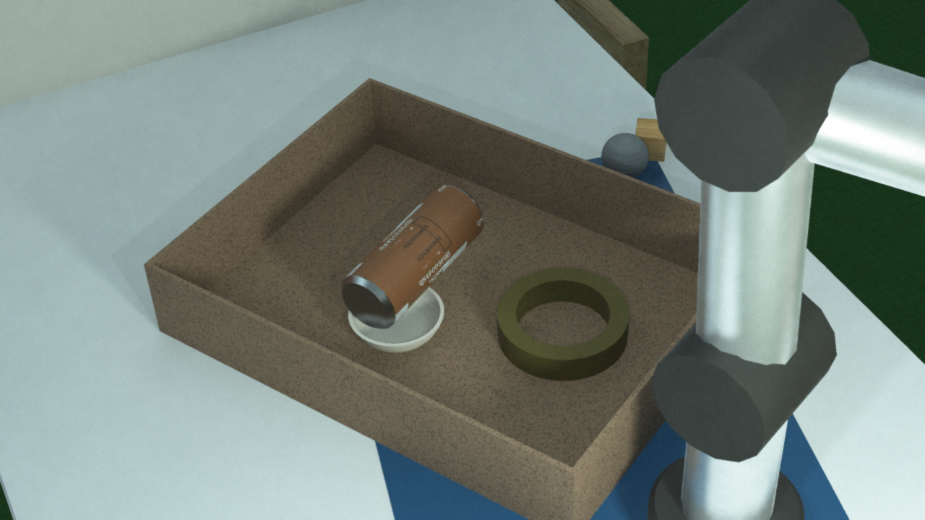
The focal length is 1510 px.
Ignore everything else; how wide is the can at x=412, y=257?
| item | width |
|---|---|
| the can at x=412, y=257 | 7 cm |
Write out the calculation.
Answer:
True size = 7.0 cm (as stated)
No estimate is needed, so the answer is 7.0 cm.
